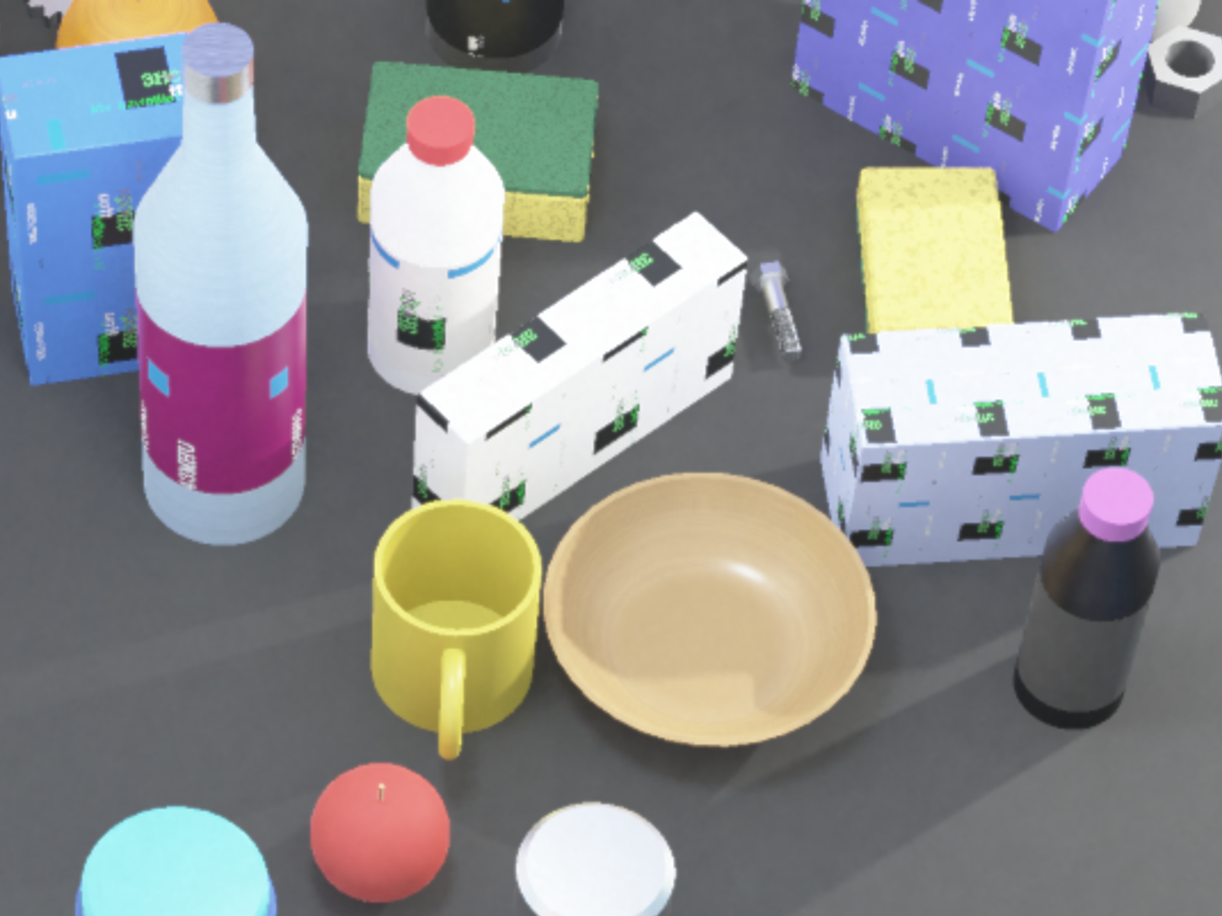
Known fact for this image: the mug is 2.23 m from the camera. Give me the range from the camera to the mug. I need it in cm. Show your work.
Depth: about 223.0 cm (from the question)
No estimate is needed, so the answer is 223.0 cm.
